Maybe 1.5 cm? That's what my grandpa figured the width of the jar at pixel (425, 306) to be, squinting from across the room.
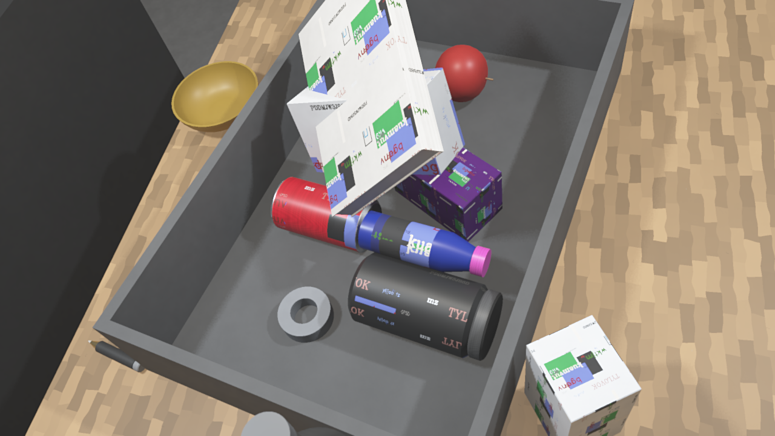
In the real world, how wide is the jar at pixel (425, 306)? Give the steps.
Distance ≈ 67.4 cm
Endpoints: (413, 341), (434, 270)
Apparent span = √((434 − 413)² + (341 − 270)²) = 74 px
Focal length ≈ 650 px
True span = distance × apparent span ÷ focal length = 67.4 × 74 ÷ 650 = 7.7 cm
